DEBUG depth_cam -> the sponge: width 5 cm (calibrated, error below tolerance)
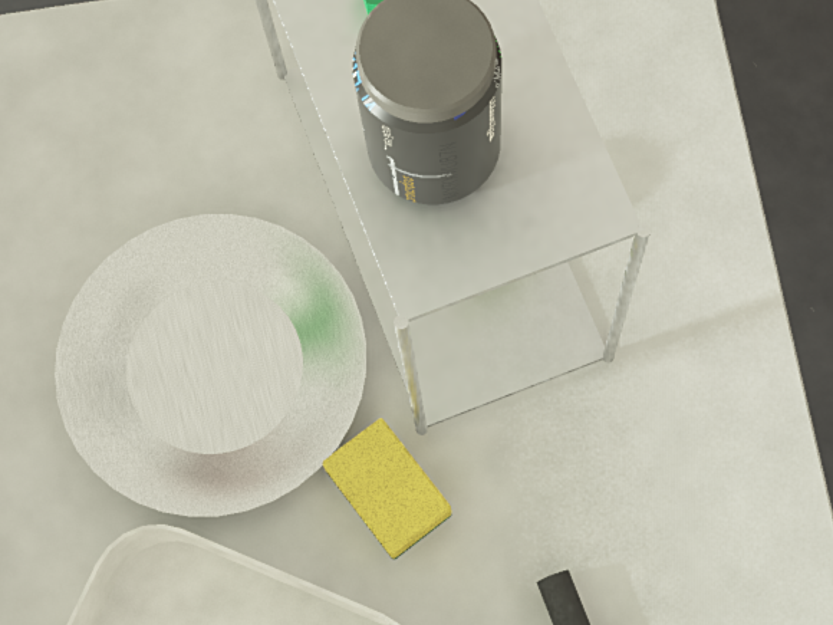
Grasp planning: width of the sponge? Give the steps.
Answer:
True size ≈ 5.0 cm (as stated)
No estimate is needed, so the answer is 5.0 cm.
